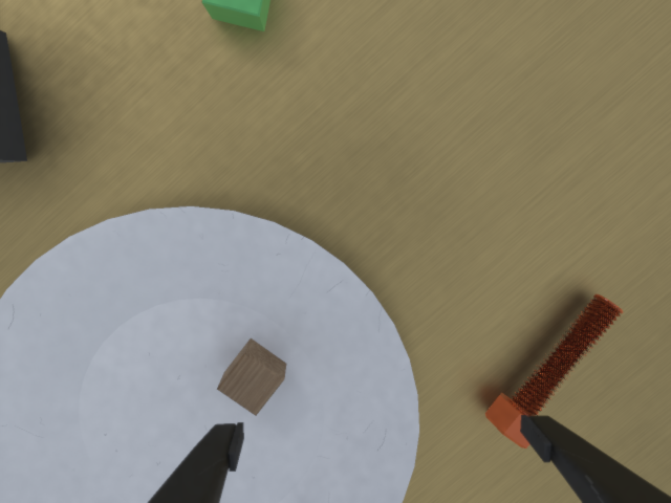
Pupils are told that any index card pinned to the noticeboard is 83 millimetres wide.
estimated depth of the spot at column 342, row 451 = 269 millimetres
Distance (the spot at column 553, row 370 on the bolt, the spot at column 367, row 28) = 191 millimetres
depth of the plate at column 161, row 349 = 261 millimetres
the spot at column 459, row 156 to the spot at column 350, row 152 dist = 55 millimetres
